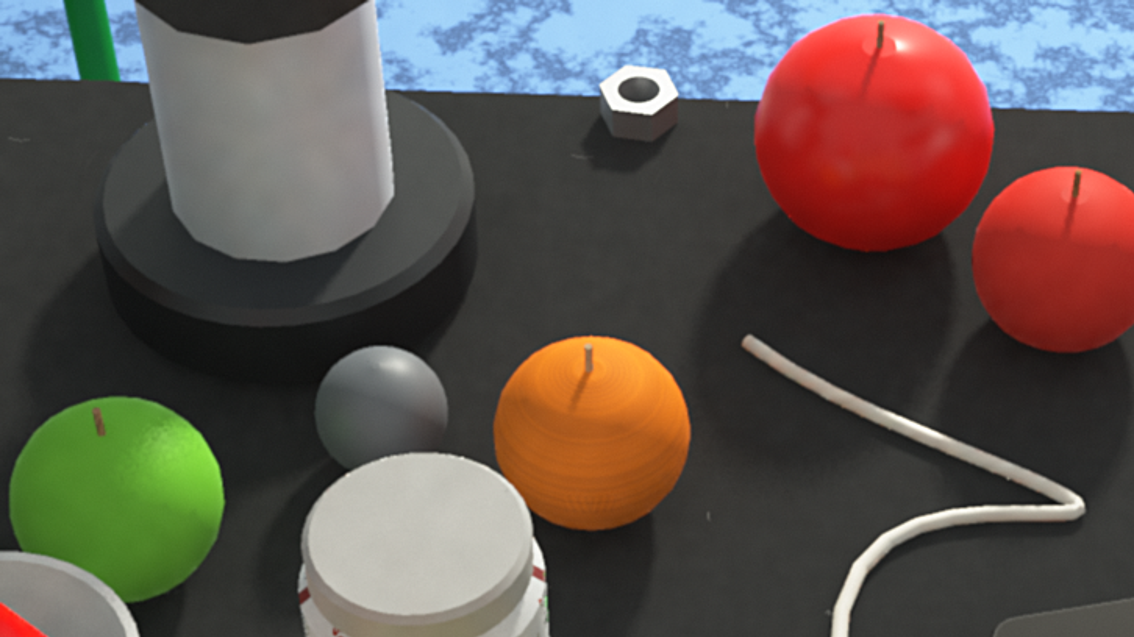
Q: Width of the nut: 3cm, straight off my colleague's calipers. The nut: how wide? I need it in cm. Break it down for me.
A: Real size ≈ 3.0 cm (your figure)
No estimate is needed, so the answer is 3.0 cm.
